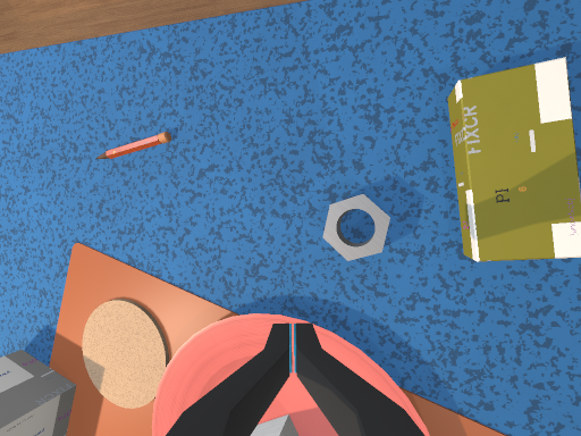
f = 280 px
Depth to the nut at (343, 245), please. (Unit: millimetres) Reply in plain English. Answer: The scene depth at the nut at (343, 245) is 183 mm.
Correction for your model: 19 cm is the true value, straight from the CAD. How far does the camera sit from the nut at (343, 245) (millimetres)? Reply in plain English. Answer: Seen from the camera, the nut at (343, 245) lies at a depth of 190 mm.
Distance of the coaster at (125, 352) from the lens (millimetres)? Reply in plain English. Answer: The camera is separated from the coaster at (125, 352) by 271 mm.
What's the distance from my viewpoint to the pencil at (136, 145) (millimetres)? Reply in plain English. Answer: The z-distance from the camera to the pencil at (136, 145) is 257 mm.
